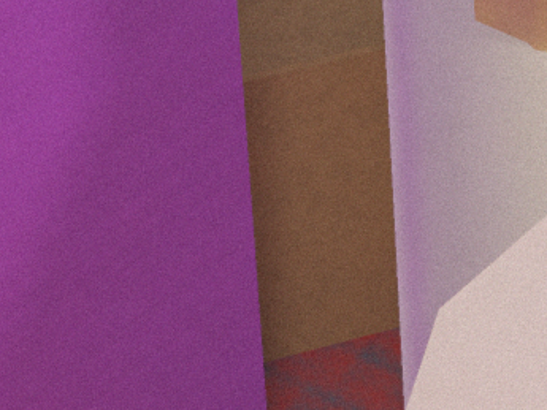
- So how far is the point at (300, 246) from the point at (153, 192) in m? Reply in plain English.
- The point at (300, 246) and the point at (153, 192) are 0.086 m apart.
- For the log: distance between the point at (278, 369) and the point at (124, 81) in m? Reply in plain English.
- The vector from the point at (278, 369) to the point at (124, 81) has a length of 0.136 m.
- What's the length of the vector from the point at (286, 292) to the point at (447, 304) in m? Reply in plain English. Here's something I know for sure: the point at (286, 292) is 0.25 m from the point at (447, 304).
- Going straight from the point at (286, 292) to the point at (447, 304) covers 0.25 m.
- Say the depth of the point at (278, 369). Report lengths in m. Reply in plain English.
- The z-distance from the camera to the point at (278, 369) is 0.51 m.
